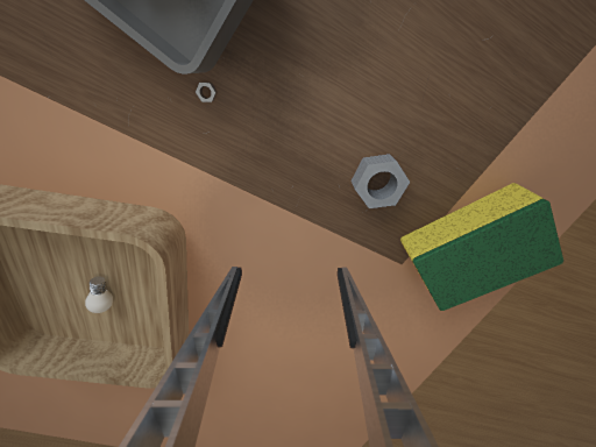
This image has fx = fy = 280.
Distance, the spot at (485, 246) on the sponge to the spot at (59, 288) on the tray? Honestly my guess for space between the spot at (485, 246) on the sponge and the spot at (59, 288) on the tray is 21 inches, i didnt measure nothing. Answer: 16.8 inches.
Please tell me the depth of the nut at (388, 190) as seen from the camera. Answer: 9.6 inches.
